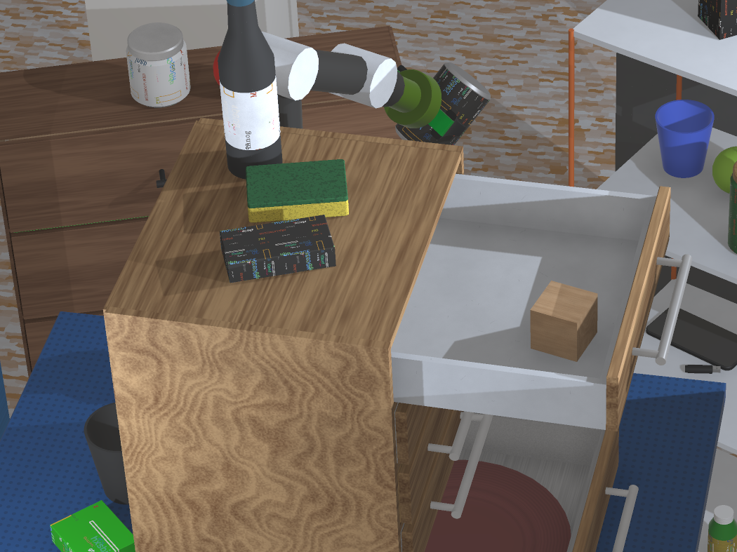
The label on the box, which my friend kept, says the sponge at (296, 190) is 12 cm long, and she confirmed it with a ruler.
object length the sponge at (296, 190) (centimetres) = 12
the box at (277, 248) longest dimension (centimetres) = 13
